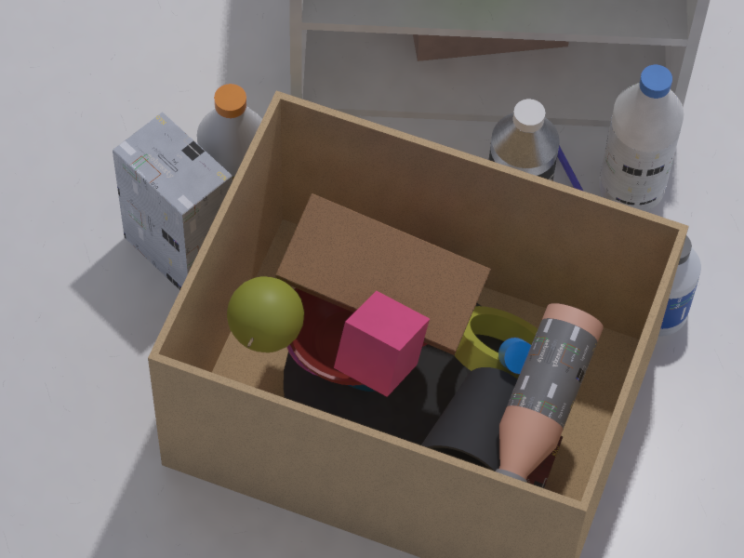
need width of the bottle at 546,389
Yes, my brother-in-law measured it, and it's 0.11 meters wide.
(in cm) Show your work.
Actual size = 11.0 cm (given)
No estimate is needed, so the answer is 11.0 cm.
